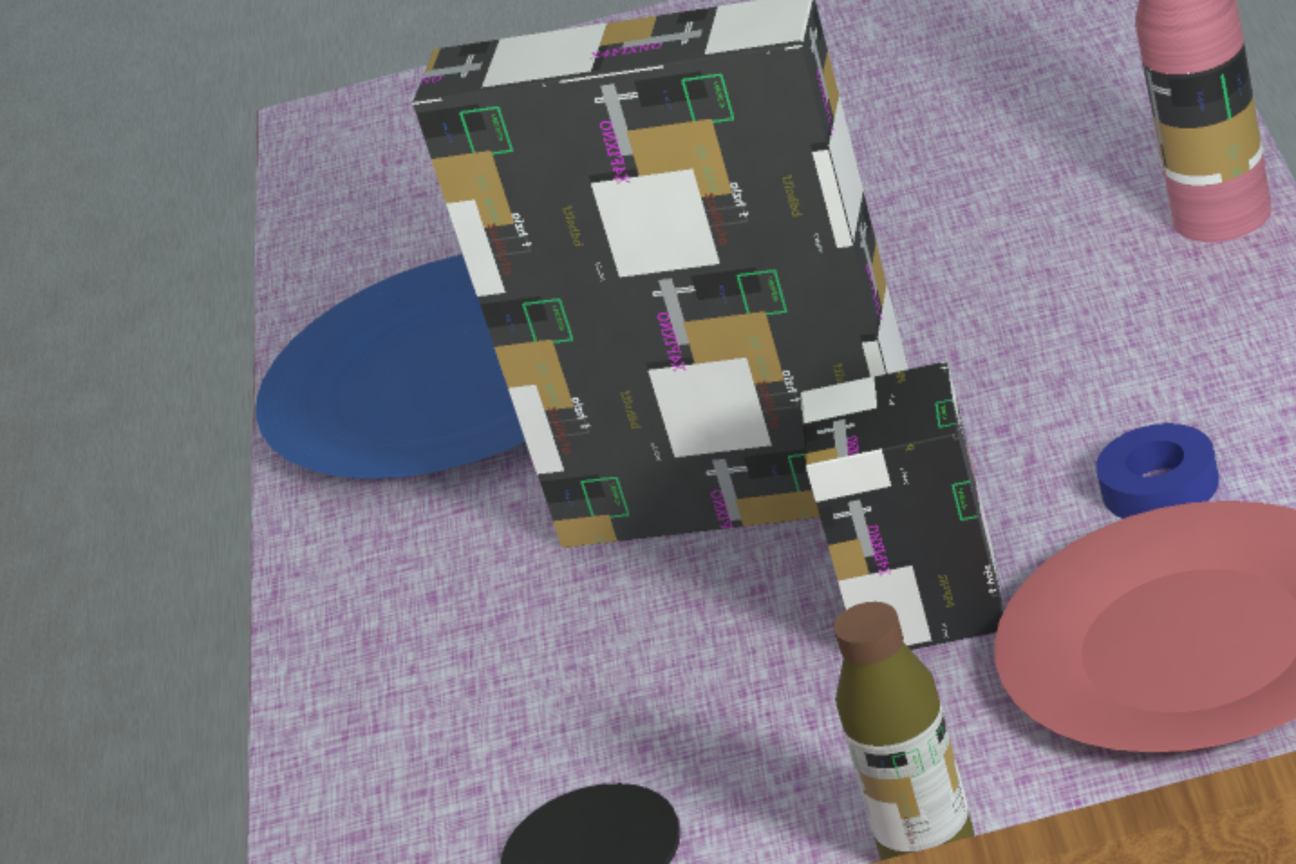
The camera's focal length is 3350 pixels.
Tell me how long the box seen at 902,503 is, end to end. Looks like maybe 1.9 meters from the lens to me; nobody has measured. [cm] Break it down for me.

Distance ≈ 172.2 cm
Edges: (868, 378), (933, 645)
Apparent size = √((933 - 868)² + (645 - 378)²) = 275 px
Real size = distance · apparent size / focal length = 172.2 · 275 / 3350 = 14.1 cm
